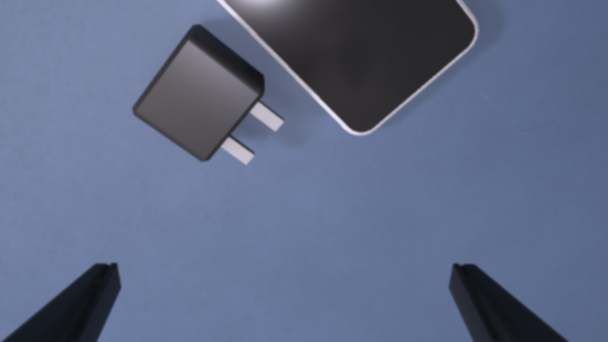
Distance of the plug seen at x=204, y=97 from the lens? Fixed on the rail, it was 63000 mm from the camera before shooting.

About 208 mm, going by the photo. Is 63000 mm a typo?

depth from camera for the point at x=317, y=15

213 mm, roughly.

